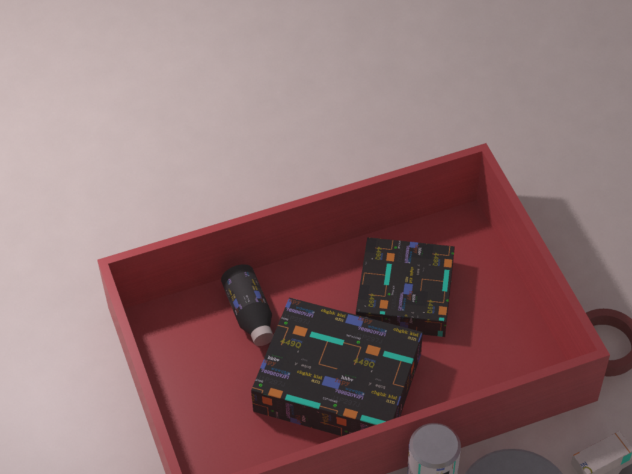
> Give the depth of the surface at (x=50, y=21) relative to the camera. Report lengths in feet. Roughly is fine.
8ft.
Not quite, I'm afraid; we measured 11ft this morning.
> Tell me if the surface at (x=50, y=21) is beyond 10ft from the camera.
Yep.
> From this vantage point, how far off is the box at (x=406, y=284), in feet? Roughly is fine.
9ft.
